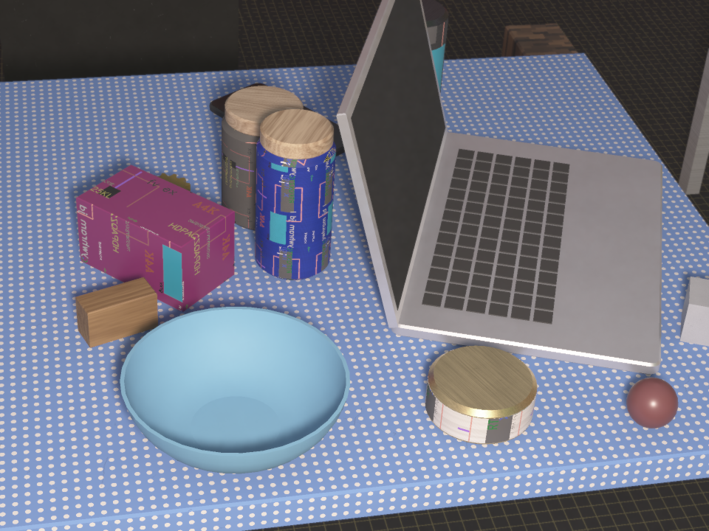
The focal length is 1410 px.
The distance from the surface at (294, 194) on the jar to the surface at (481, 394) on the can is 24 centimetres.
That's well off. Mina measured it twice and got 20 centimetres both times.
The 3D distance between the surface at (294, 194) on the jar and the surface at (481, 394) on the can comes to 20 centimetres.
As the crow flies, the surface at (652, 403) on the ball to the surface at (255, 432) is 25 centimetres.
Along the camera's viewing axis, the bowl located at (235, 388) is 92 centimetres out.
